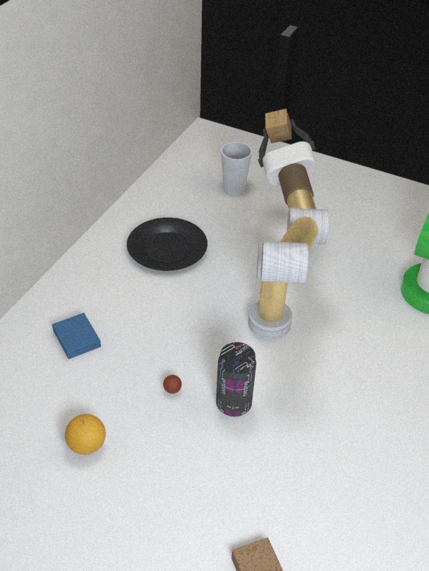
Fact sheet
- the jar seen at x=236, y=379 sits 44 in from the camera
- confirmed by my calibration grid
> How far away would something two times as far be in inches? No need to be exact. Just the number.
88
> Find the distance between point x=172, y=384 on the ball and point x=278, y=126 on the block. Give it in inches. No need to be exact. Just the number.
21
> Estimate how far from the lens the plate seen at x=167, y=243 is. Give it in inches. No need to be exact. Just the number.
59
